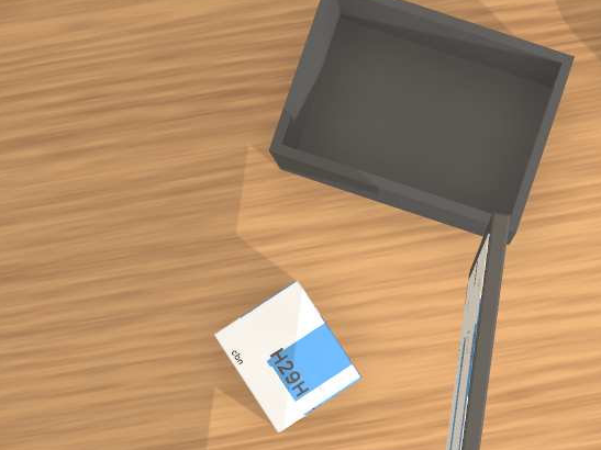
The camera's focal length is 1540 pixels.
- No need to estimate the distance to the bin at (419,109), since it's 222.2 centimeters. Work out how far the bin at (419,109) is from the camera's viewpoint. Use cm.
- 222.2 centimeters
